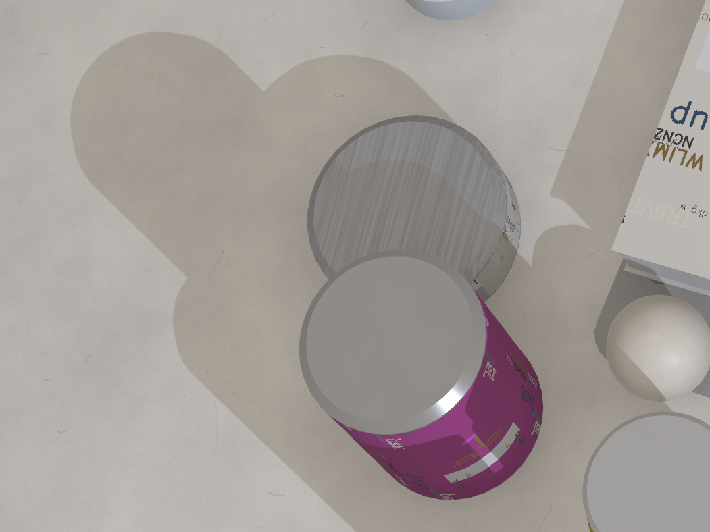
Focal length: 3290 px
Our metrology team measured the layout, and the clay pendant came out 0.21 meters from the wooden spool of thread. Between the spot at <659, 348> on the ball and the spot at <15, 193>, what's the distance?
0.31 meters
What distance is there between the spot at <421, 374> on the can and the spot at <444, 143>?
0.14 meters
